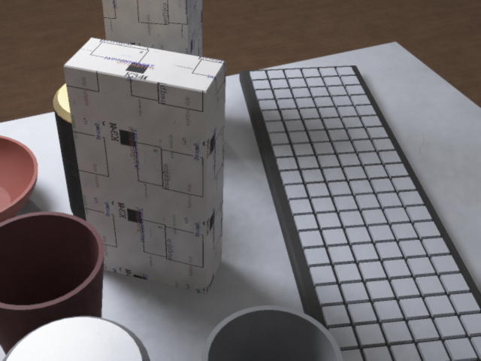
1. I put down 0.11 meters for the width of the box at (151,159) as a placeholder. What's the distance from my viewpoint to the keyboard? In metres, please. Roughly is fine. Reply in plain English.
The range from the camera to the keyboard is 0.55 meters.
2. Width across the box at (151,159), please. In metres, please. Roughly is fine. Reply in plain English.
Edge to edge, the box at (151,159) spans 0.1 meters.
